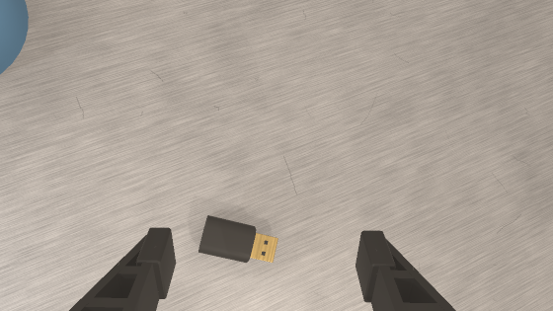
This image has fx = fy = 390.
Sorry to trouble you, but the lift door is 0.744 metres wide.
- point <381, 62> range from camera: 0.223 metres
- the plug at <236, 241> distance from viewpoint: 0.182 metres
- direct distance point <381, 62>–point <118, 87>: 0.143 metres
